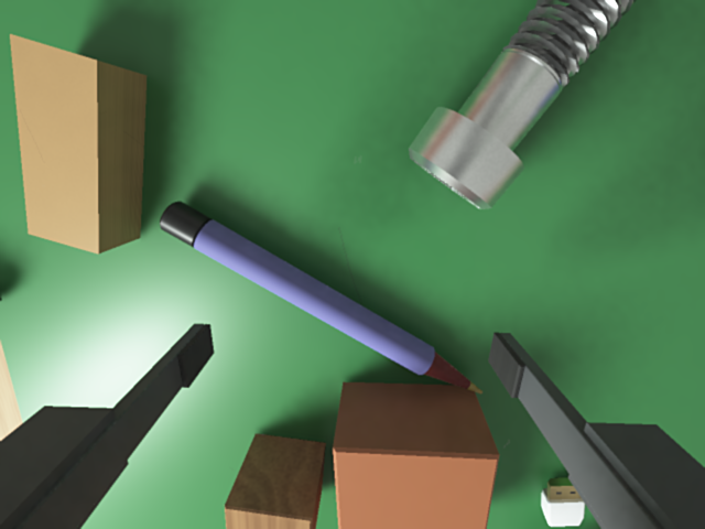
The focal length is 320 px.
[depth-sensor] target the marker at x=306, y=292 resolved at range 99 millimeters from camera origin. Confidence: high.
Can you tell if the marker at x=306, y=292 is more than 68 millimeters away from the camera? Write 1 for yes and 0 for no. 1
